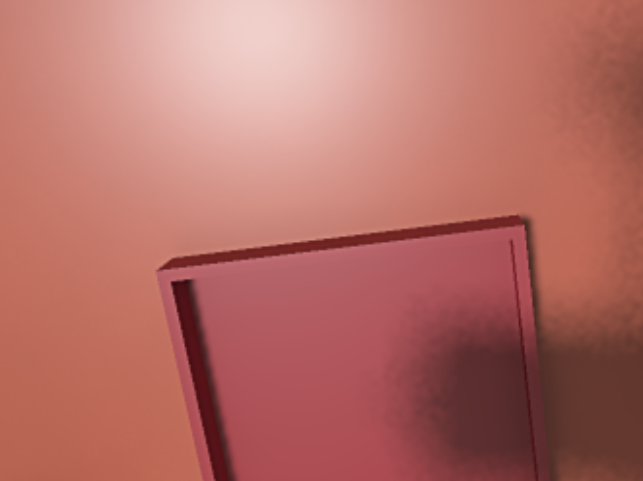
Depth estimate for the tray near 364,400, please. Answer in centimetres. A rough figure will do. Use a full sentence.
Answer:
The tray near 364,400 is at a depth of 28 centimeters.
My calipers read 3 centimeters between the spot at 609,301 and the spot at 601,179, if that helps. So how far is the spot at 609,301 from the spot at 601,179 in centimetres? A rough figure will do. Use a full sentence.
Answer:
The segment joining the spot at 609,301 and the spot at 601,179 has a length of 3 centimeters.
